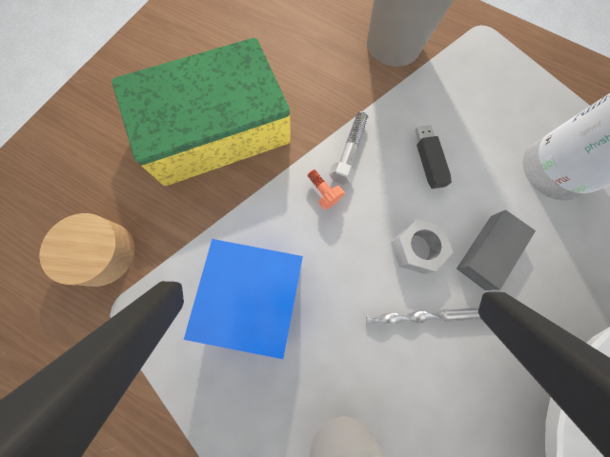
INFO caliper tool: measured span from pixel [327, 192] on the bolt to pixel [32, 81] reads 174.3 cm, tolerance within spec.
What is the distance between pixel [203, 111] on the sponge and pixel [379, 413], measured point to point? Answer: 30 cm
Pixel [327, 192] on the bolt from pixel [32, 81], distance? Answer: 174.3 cm
